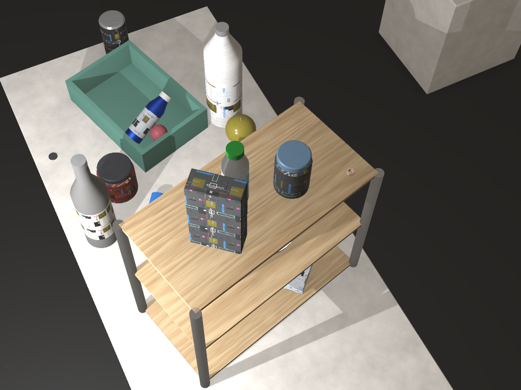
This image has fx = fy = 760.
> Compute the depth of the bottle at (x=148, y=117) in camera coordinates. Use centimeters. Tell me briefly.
Somewhere near 181.6 cm.
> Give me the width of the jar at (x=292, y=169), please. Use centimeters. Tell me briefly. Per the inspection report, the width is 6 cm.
It's 6 cm, as stated.
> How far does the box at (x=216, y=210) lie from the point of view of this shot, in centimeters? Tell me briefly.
The depth is 111.9 cm.
